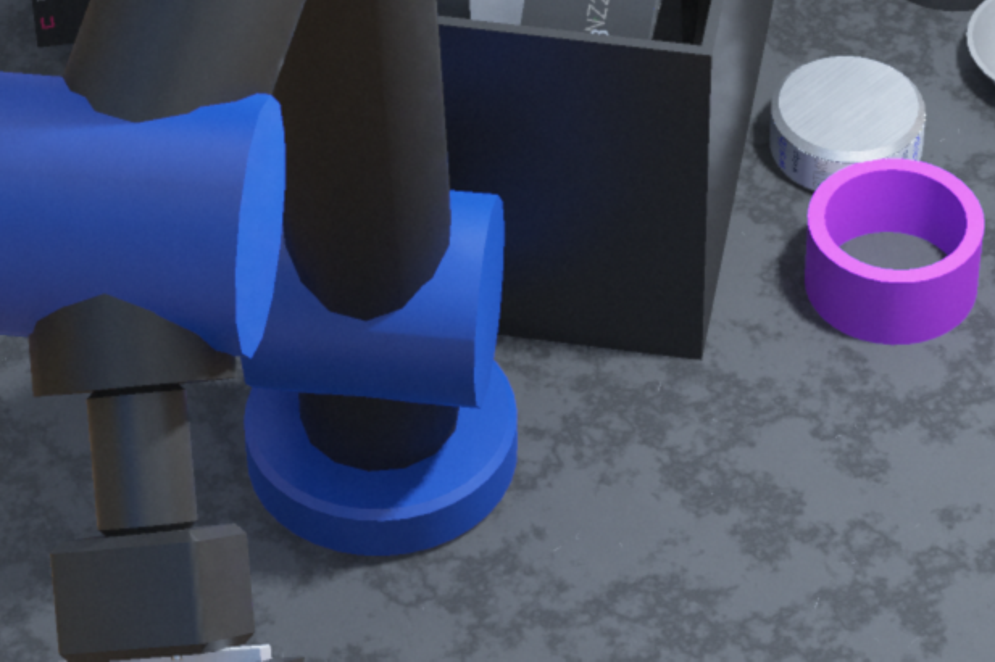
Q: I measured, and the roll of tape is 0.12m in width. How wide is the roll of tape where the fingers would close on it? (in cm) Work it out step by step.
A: True span ~ 12.0 cm (given)
So the width is 12.0 cm.
